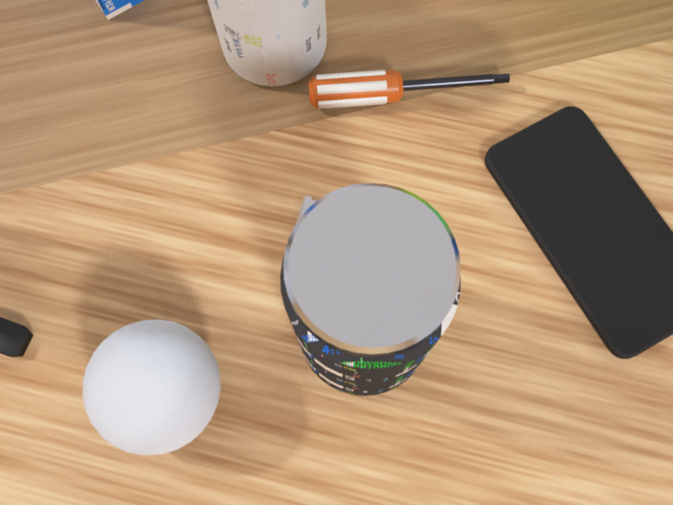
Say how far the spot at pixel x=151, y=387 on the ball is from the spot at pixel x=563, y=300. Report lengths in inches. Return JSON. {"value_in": 9}
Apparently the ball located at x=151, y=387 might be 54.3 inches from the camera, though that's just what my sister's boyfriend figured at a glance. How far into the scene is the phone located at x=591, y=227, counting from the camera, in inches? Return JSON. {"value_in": 15.6}
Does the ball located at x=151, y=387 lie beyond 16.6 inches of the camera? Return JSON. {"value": false}
